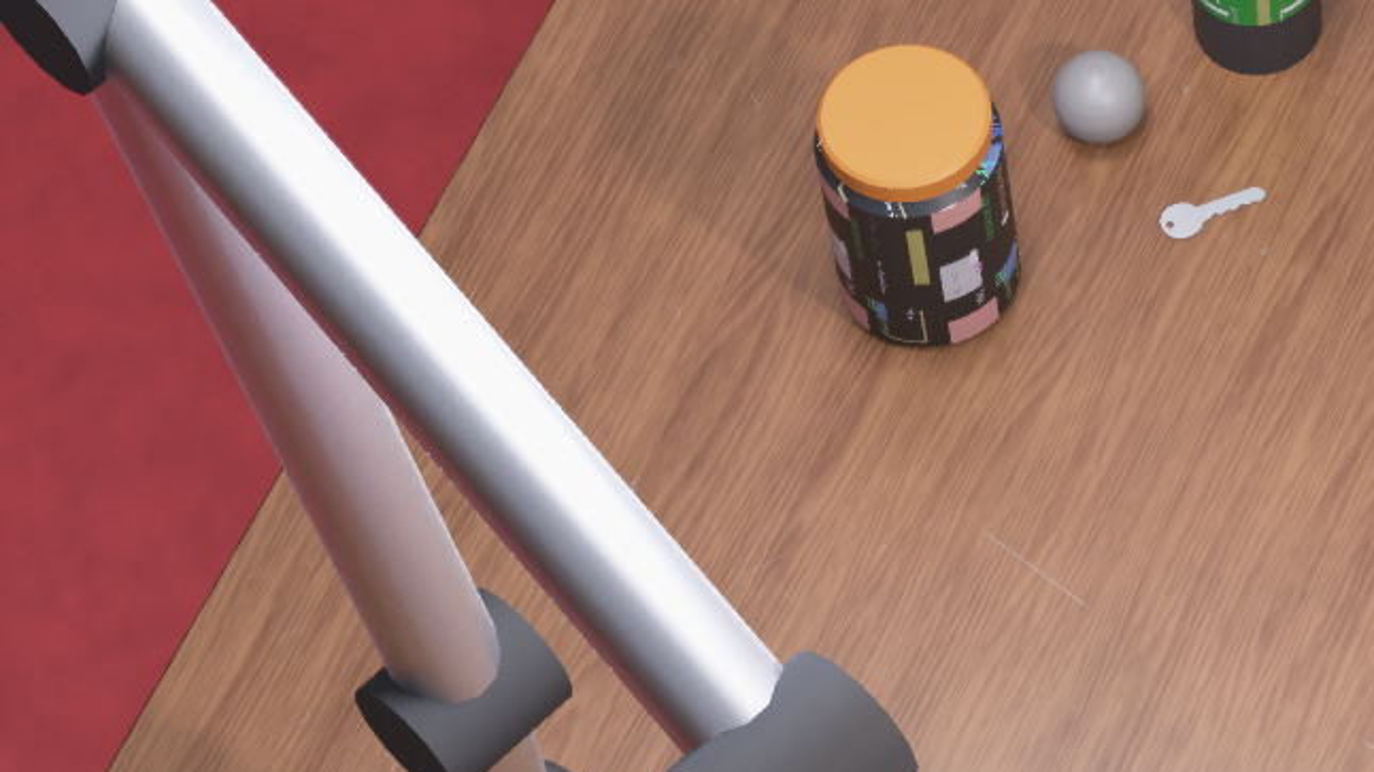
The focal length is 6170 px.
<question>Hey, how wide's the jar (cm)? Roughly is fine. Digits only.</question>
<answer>8</answer>
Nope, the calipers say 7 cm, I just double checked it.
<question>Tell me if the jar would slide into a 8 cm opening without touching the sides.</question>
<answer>yep</answer>
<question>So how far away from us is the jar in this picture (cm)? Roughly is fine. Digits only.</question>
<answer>232</answer>
